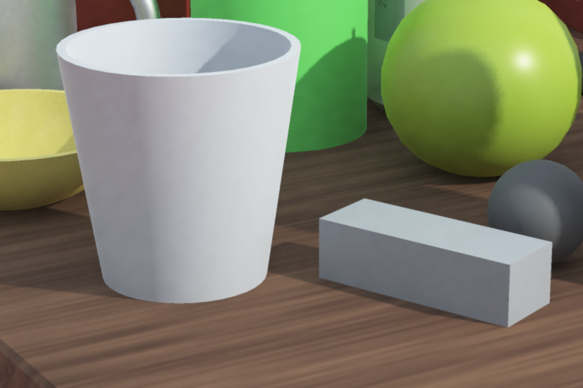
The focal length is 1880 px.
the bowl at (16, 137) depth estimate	73.5 cm
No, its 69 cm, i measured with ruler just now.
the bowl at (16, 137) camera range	69 cm
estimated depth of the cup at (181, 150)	54.1 cm
